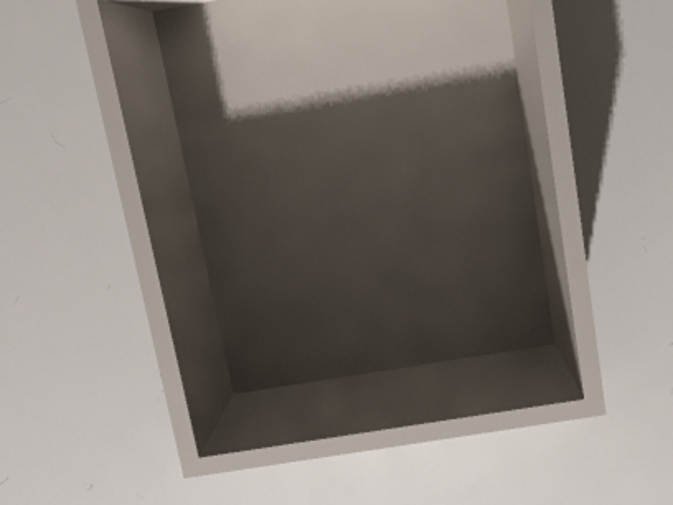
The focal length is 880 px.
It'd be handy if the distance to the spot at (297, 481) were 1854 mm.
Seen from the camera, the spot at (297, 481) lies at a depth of 377 mm.
